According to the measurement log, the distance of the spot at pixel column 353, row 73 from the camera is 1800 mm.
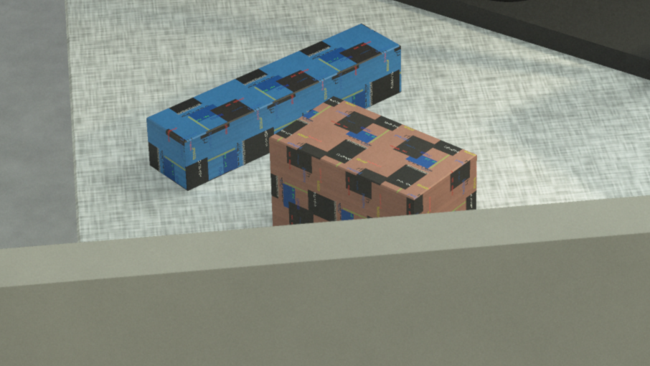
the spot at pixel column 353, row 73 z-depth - 1800 mm
